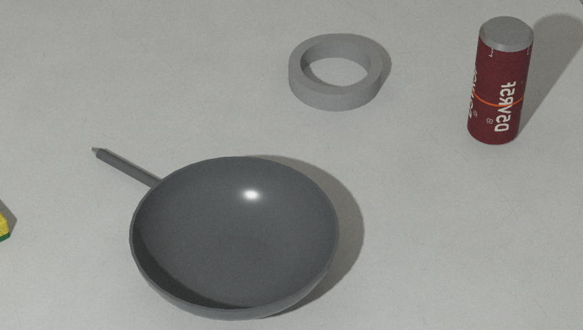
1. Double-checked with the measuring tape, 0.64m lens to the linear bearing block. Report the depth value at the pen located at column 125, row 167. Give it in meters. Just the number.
1.34
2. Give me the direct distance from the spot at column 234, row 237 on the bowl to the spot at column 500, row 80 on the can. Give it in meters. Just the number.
0.3
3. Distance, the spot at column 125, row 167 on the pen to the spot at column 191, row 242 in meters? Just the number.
0.12
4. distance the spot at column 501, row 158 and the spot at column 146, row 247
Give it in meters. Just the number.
0.38
